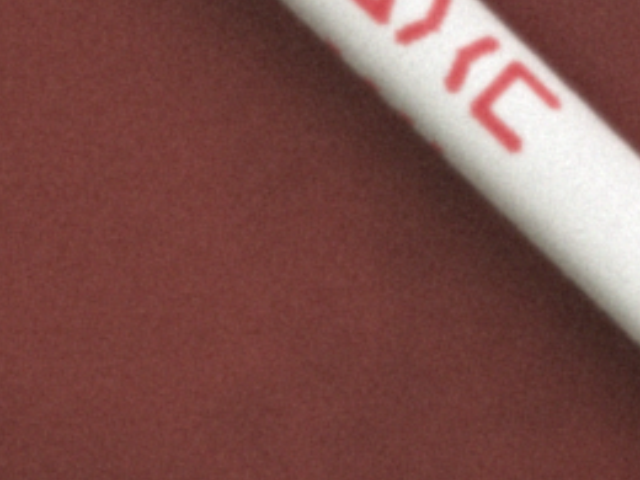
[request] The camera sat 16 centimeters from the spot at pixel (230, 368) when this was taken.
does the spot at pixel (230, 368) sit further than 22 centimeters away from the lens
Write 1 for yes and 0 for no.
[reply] 0
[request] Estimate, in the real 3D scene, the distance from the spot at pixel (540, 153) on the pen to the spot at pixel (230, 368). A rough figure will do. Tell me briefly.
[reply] It comes to 4 centimeters.
